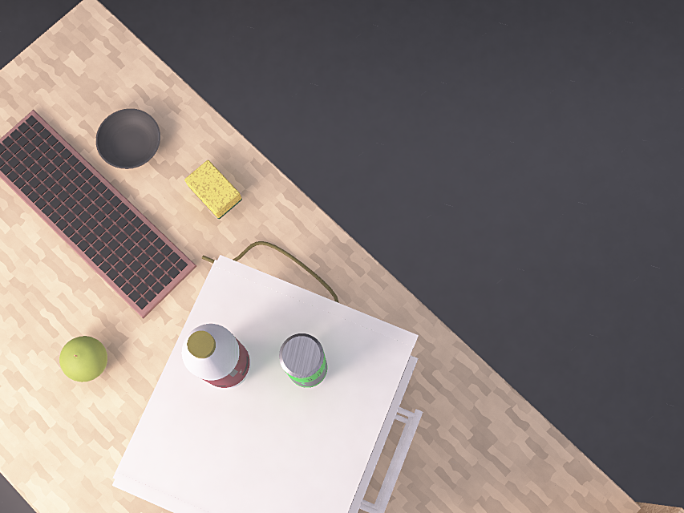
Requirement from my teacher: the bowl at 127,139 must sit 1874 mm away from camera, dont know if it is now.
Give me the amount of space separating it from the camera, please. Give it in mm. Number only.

1522

